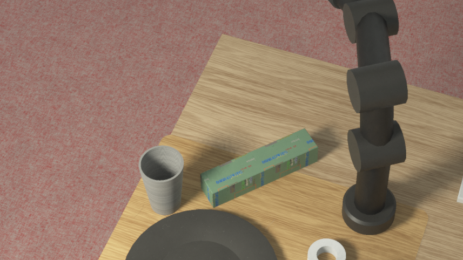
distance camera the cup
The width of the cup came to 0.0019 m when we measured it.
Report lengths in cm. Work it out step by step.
0.0019 m can't be right, so I'll go by the picture.
True size: about 6.1 cm
Endpoints: (142, 180), (182, 180)
Size in pixels = 182 - 142 = 40 px
Focal length: about 1190 px
Distance = focal length * true size / size in pixels = 1190 * 6.1 / 40 = 181.5 cm
